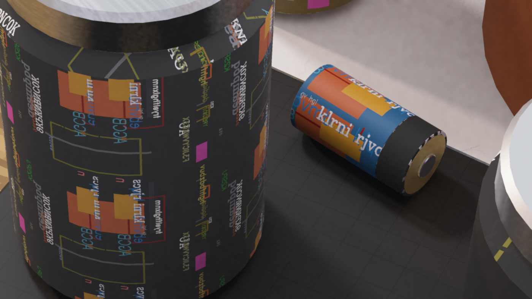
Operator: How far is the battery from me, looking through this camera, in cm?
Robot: Approx. 57.2 cm.
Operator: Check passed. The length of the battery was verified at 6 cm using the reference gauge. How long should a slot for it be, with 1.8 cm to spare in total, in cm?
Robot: 7.8 cm.
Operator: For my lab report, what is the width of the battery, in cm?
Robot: Approx. 2.8 cm.
